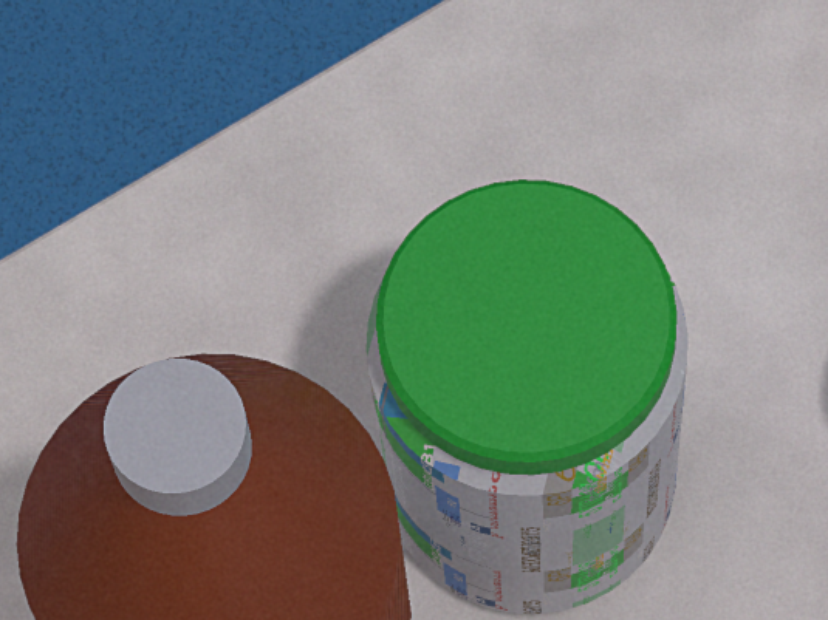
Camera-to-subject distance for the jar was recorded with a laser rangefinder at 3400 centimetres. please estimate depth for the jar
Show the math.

3400 centimetres can't be right, so I'll go by the picture.
True span ≈ 8.2 cm
Opposite edges: (373, 396), (683, 396)
Apparent span = 683 - 373 = 310 px
Focal length ≈ 3780 px
Depth = focal length × true span / apparent span = 3780 × 8.2 / 310 = 100.0 cm
